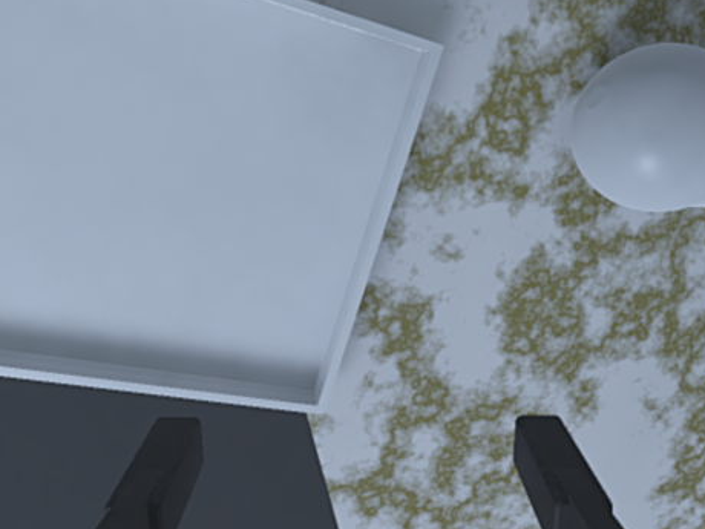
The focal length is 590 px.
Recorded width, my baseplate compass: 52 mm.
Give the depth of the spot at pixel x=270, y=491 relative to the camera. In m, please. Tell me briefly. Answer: Roughly 0.219 metres.
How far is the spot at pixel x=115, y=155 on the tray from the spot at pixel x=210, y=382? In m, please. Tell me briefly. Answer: Around 0.075 metres.
